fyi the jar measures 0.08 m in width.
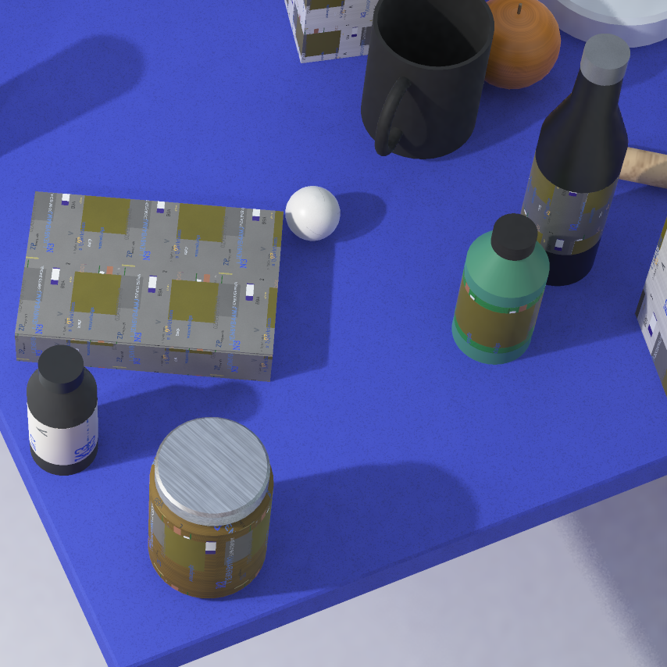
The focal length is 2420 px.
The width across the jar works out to 0.08 m.
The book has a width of 0.19 m.
